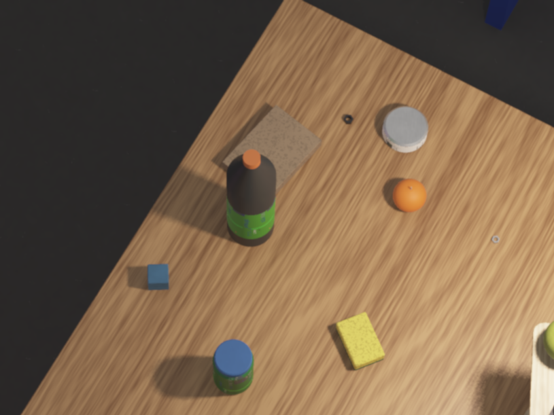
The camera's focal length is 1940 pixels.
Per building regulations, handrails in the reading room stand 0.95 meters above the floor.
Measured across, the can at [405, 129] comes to 0.08 meters.
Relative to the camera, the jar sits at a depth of 3.39 meters.
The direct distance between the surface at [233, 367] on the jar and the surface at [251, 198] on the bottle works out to 0.3 meters.
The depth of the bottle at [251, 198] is 3.37 meters.
